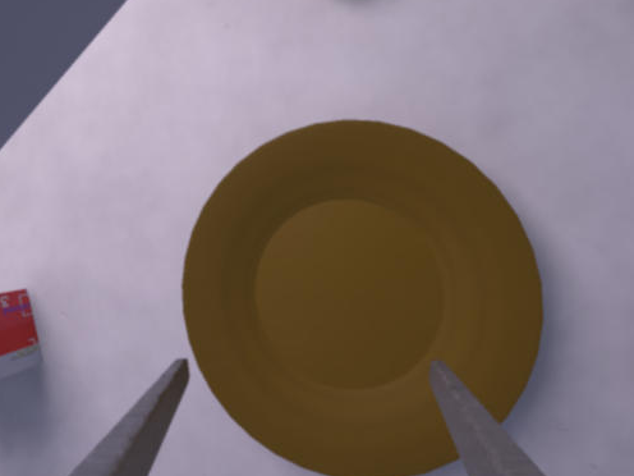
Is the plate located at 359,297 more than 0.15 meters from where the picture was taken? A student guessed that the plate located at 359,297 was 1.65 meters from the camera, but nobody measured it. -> Yes
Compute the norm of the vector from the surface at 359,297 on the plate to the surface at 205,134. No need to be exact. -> 0.15 meters or so.
